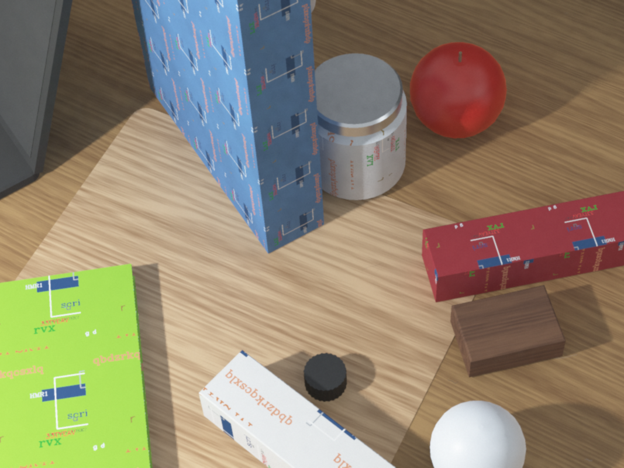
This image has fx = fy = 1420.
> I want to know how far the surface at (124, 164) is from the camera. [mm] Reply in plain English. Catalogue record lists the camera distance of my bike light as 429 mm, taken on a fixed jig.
The depth of the surface at (124, 164) is 1190 mm.
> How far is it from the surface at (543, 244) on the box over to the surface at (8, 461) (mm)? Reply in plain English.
The distance from the surface at (543, 244) on the box to the surface at (8, 461) is 428 mm.
